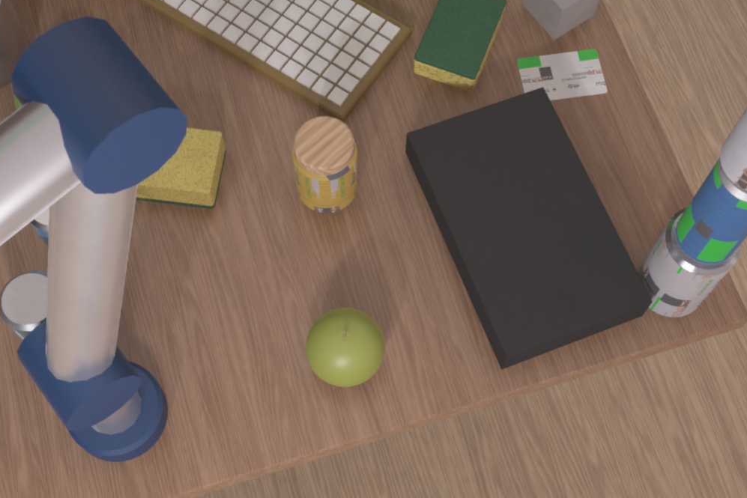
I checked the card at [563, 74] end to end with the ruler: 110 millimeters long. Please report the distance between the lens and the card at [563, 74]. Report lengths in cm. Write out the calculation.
Actual size ≈ 11.0 cm (your figure)
Opposite edges: (522, 81), (601, 70)
Apparent size = √((601 − 522)² + (81 − 70)²) = 80 px
Focal length ≈ 1100 px
Depth = focal length × actual size ÷ apparent size = 1100 × 11.0 ÷ 80 = 151.2 cm
